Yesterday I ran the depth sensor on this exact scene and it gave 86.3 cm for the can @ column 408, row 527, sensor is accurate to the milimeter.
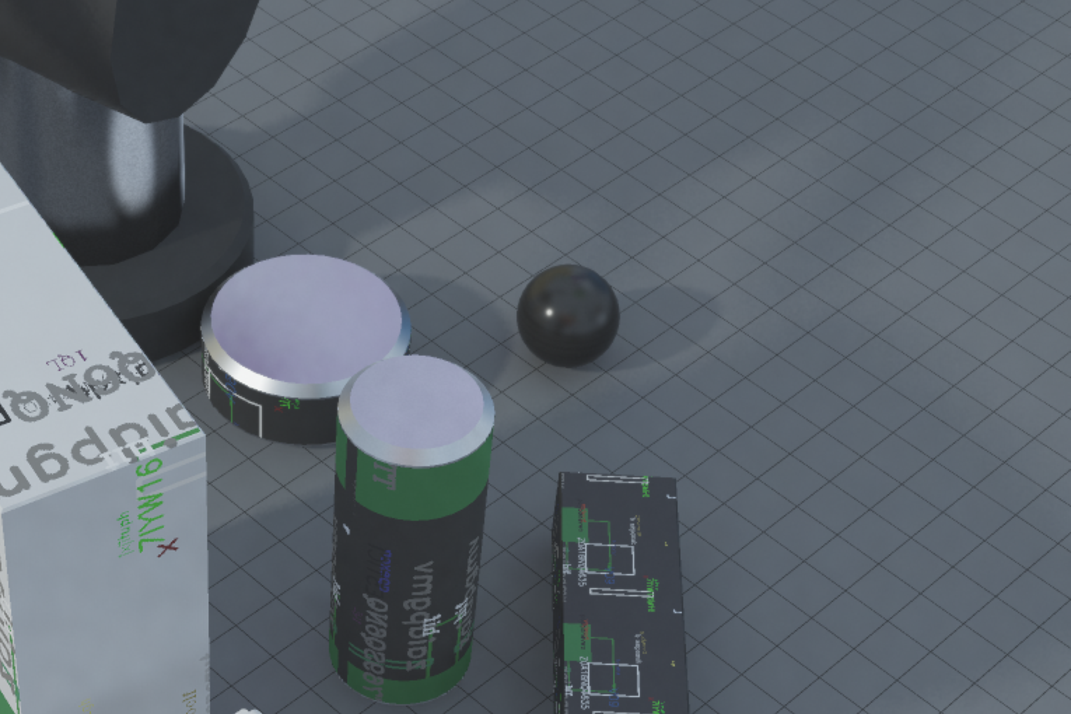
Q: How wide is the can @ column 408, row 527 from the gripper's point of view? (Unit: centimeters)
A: 5.1 cm wide.
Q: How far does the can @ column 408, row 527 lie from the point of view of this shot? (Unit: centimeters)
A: The depth is 86.3 cm.
